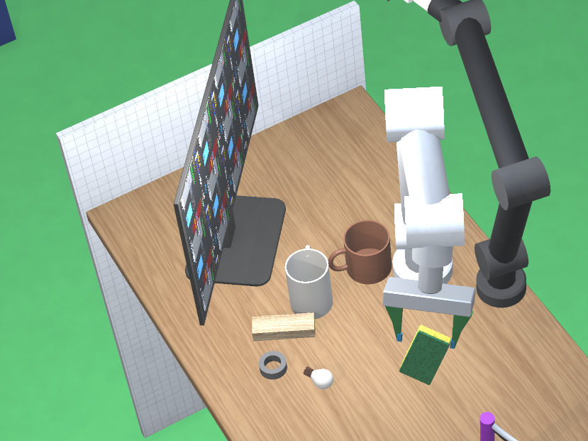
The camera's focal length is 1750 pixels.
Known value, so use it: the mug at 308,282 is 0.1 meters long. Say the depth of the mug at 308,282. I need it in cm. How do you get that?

Physical span = 10.0 cm (as stated)
Opposite edges: (304, 249), (313, 311)
Apparent span = √((313 - 304)² + (311 - 249)²) = 63 px
Depth = focal length × physical span / apparent span = 1750 × 10.0 / 63 = 277.8 cm
